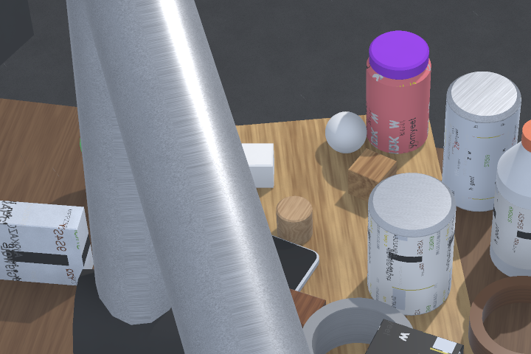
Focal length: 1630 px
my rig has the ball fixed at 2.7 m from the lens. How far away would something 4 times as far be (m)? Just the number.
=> 10.8
